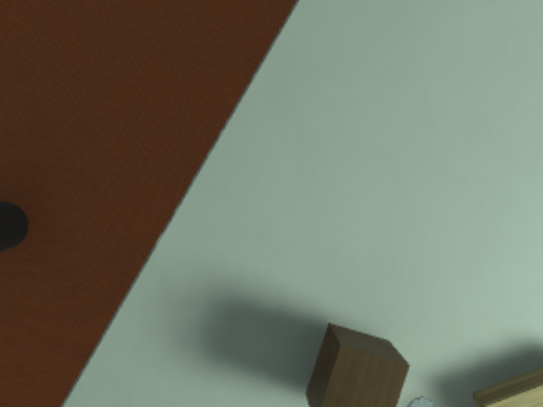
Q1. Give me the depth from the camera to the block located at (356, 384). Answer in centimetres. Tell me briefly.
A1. Estimated at 43.8 cm.

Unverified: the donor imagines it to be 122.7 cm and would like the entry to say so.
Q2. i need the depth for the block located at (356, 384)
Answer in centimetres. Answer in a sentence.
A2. The block located at (356, 384) sits about 43.8 cm away.

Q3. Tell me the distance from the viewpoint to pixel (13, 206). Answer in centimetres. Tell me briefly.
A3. 116.8 cm, roughly.

